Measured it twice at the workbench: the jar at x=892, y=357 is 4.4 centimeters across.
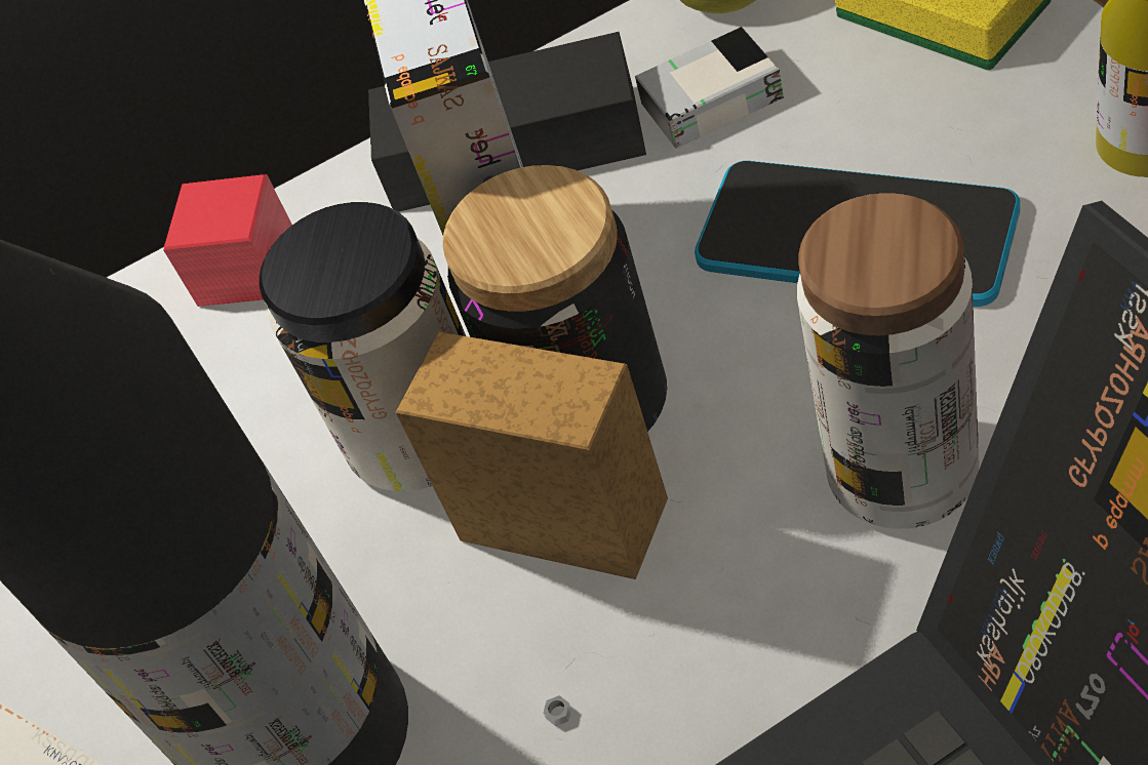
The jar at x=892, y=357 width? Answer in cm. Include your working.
Real size ≈ 4.4 cm (from the question)
So the width is 4.4 cm.
